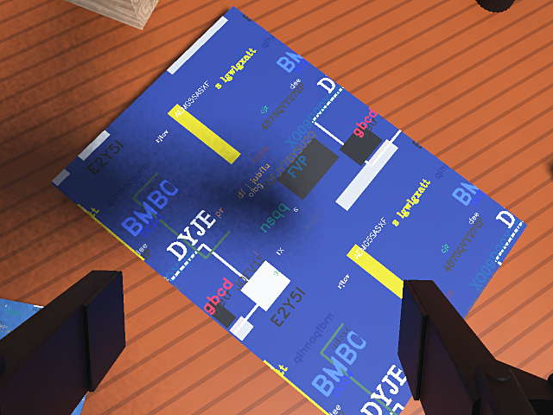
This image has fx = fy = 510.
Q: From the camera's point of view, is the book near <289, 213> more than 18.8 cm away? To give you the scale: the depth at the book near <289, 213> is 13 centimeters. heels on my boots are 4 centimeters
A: no
